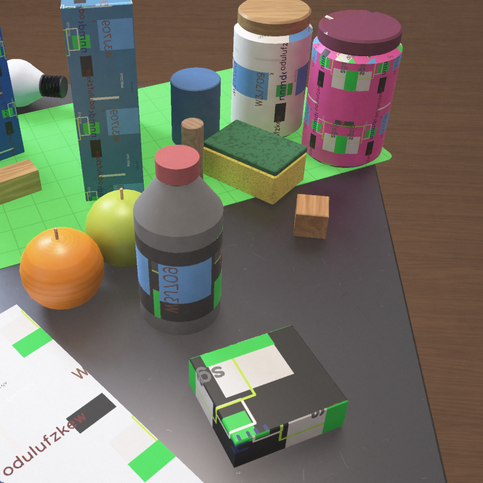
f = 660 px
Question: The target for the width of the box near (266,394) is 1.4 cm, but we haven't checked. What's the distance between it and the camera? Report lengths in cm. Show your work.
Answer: True size ~ 8.5 cm
Endpoints: (206, 415), (324, 369)
Size in pixels = sqrt((324 - 206)**2 + (415 - 369)**2) = 127 px
Distance from the camera = focal length * true size / size in pixels = 660 * 8.5 / 127 = 44.2 cm
